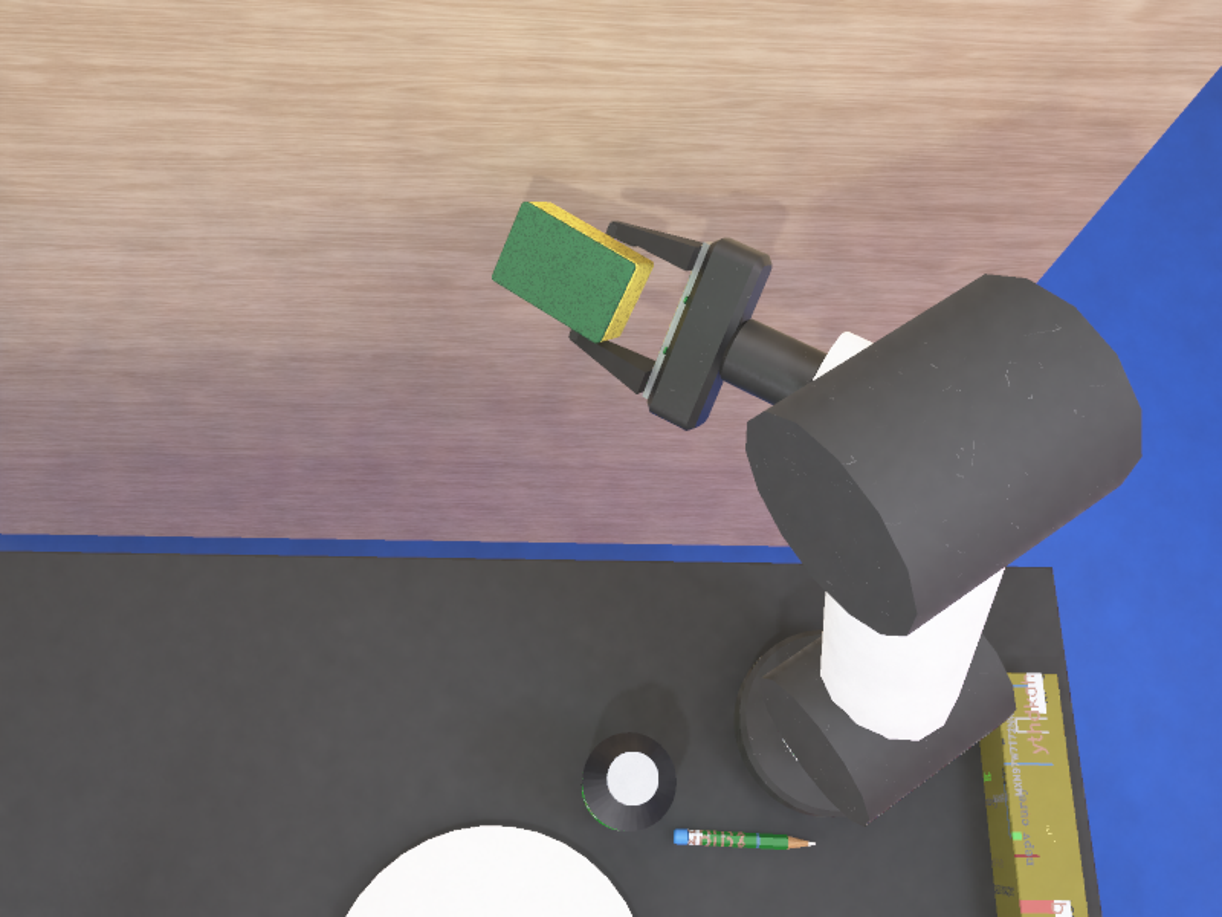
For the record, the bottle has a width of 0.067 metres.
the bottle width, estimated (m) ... 0.067
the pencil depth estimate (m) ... 0.824
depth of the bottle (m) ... 0.691
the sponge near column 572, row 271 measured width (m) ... 0.072
